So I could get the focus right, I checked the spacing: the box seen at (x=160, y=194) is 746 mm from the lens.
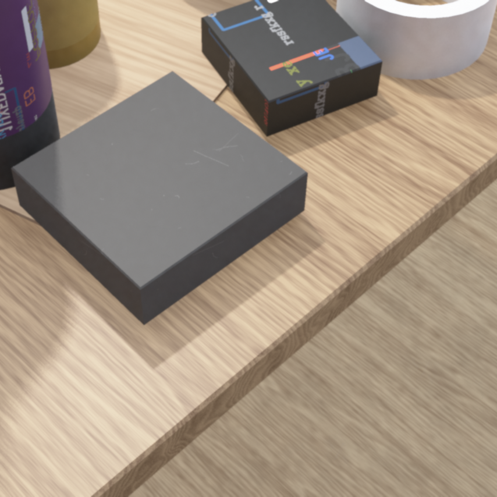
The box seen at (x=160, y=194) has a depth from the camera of 746 mm.
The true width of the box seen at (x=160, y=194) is 165 mm.
